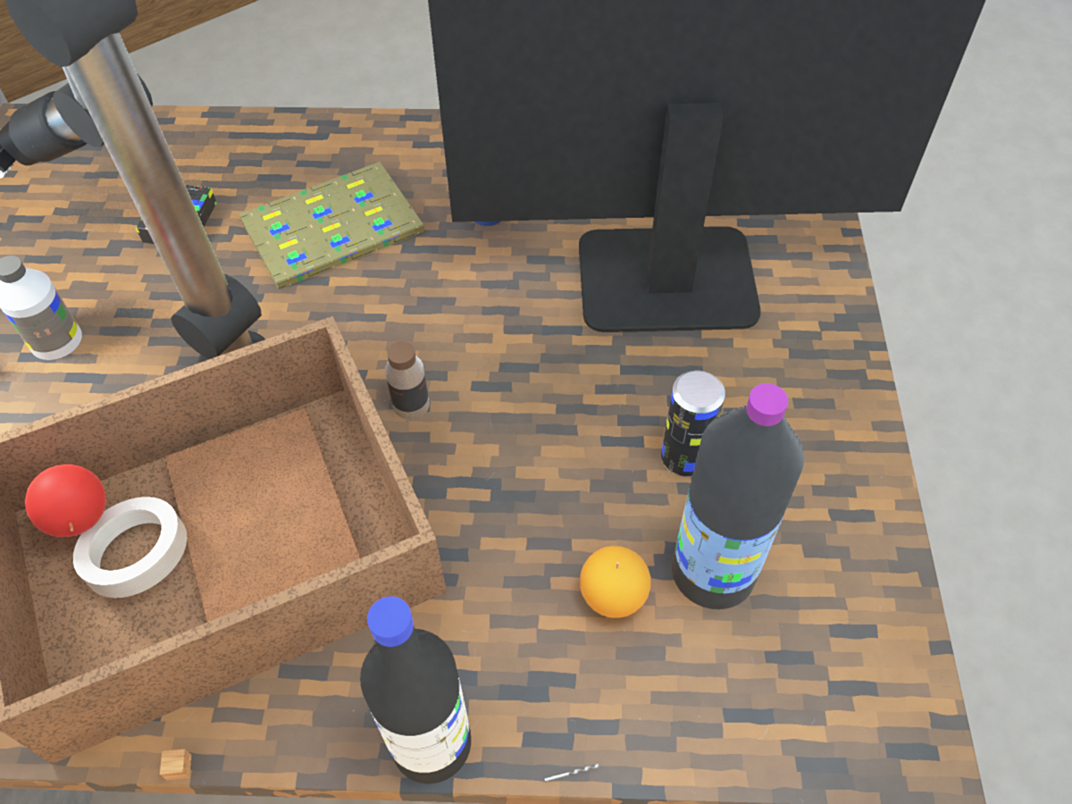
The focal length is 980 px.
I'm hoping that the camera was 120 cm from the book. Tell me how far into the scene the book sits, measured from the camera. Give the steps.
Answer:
Physical size ≈ 20.7 cm
Opposite edges: (258, 252), (402, 194)
Size in pixels = √((402 - 258)² + (252 - 194)²) = 155 px
Depth = focal length × physical size / size in pixels = 980 × 20.7 / 155 = 130.9 cm
